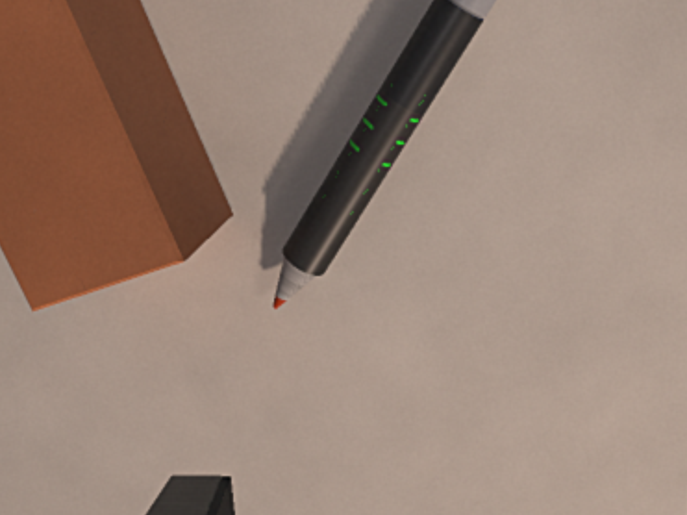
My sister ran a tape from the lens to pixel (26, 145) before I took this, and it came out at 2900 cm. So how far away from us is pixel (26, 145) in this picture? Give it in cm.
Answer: That 2900 cm doesn't fit this picture. I'd estimate 24.9 cm.
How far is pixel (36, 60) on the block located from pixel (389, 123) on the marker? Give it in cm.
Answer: 9.5 cm
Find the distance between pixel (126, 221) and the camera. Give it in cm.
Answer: 25.1 cm
